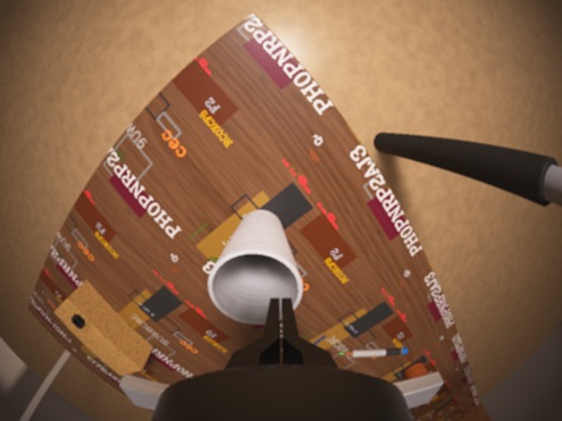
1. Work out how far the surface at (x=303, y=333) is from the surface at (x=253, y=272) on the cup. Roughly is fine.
16 cm
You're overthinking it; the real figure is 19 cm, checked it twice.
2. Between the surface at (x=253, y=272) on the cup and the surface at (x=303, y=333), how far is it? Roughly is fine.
19 cm
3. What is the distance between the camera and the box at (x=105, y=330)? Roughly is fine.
32 cm
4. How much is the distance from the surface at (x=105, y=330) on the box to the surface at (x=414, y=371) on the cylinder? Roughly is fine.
65 cm
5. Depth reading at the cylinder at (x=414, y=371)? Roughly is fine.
43 cm
